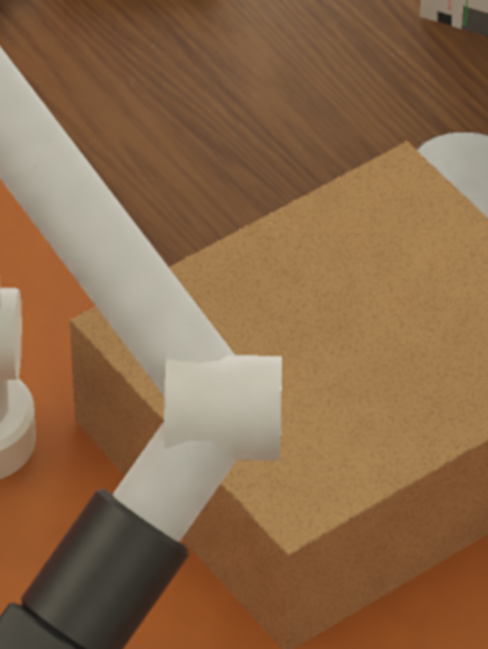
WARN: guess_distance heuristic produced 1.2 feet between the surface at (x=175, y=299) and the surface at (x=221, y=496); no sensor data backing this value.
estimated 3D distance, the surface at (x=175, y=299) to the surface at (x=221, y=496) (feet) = 0.8
